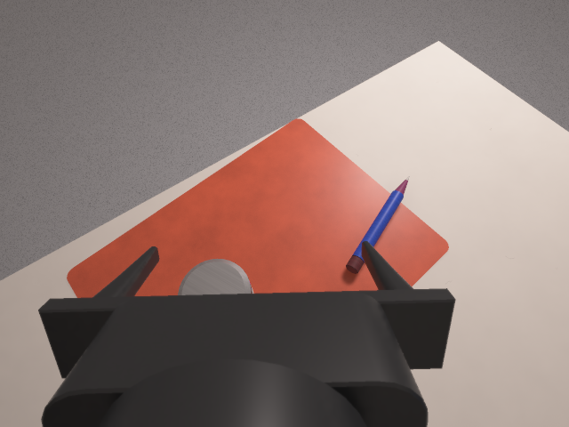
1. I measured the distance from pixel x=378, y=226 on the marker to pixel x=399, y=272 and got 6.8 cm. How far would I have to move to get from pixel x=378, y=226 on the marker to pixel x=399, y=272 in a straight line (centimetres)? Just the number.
6.8
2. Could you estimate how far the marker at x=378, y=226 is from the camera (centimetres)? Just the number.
47.4
